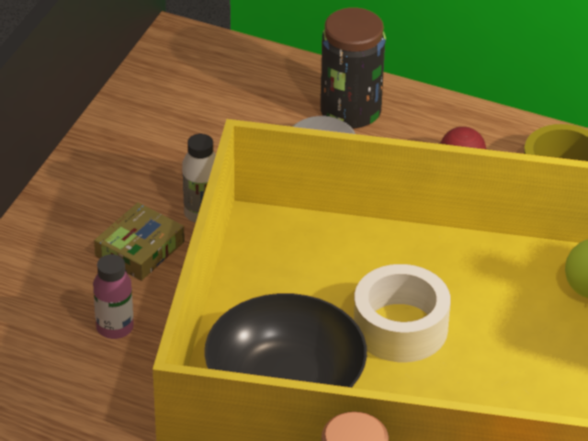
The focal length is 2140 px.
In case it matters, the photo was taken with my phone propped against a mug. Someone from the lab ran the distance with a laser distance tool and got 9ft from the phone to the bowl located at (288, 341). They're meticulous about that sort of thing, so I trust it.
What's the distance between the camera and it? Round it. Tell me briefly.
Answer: The camera sees the bowl located at (288, 341) at a depth of 9ft.
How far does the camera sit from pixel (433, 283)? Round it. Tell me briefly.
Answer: In camera coordinates, pixel (433, 283) has a depth of 9ft.
